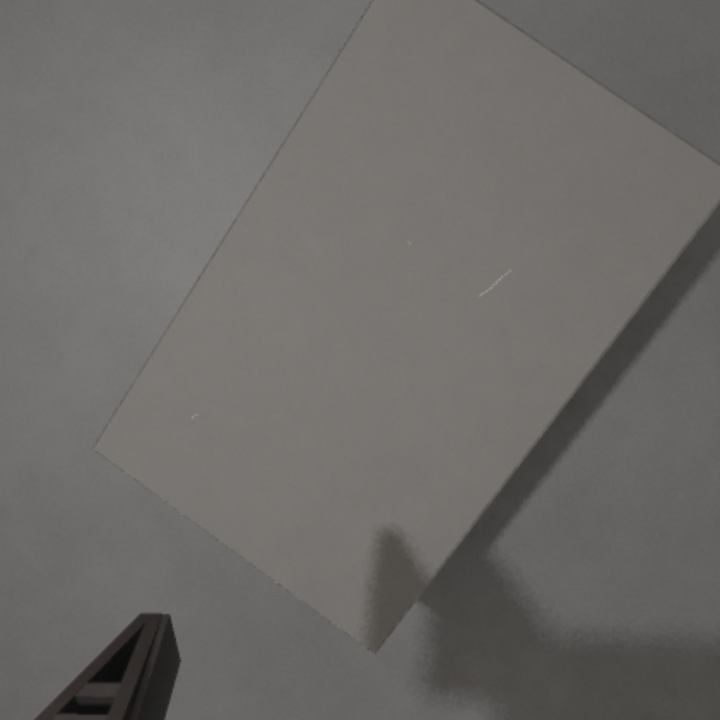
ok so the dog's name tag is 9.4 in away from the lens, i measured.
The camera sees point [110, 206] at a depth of 9.7 in.
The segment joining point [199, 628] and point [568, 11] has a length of 8.8 in.
